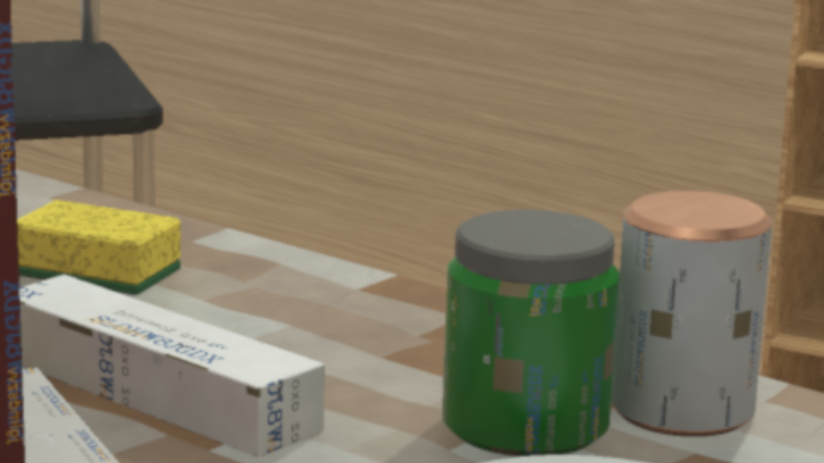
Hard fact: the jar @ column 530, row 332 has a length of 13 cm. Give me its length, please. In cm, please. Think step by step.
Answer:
Physical size = 13.0 cm (your figure)
There's nothing to calculate: the length is 13.0 cm.
